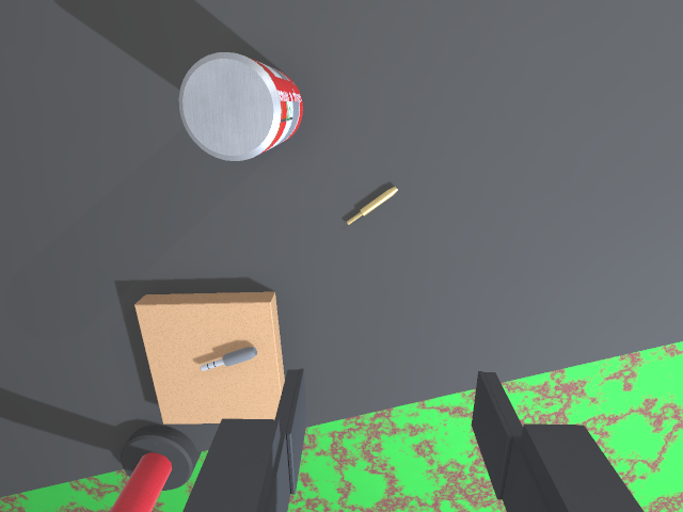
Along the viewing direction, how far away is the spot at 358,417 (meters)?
1.312
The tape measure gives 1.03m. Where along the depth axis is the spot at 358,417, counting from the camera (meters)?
1.03
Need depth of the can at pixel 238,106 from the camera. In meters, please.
0.203
